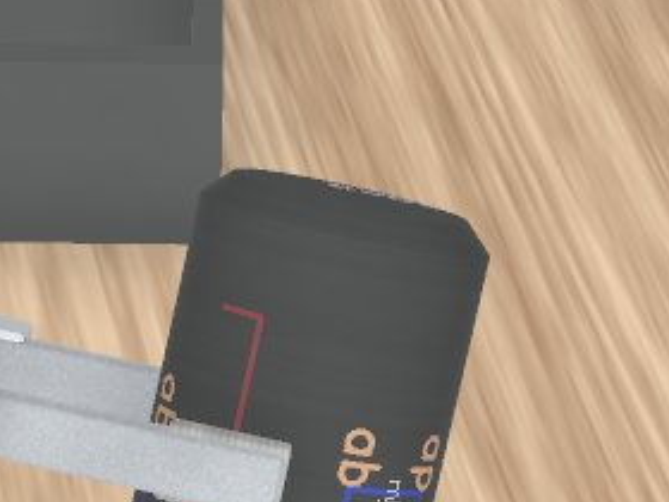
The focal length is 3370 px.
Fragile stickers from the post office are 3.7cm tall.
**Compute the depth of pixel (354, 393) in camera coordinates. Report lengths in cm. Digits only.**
68

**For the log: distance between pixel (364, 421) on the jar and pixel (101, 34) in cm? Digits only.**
53.4

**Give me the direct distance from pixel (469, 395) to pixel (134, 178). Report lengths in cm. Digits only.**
13.2

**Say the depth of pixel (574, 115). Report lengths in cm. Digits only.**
117.5

